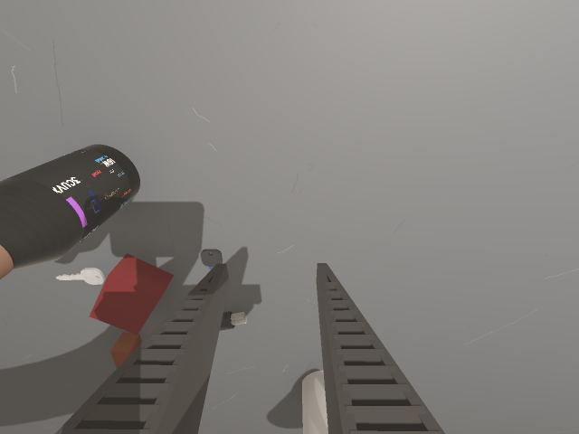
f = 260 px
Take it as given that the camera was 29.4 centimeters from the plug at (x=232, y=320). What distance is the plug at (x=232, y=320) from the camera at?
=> 29.4 centimeters
